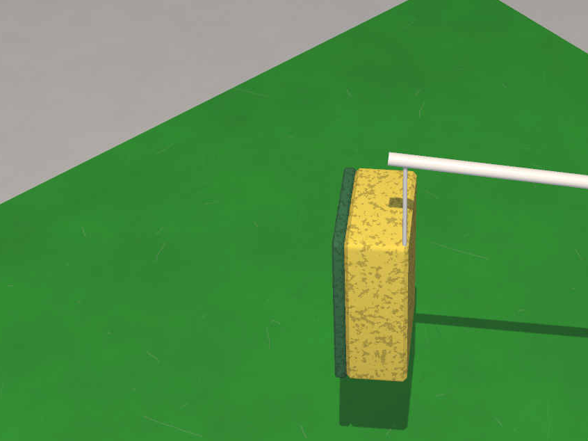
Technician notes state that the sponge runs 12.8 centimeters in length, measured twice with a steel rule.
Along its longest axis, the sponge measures 12.8 centimeters.
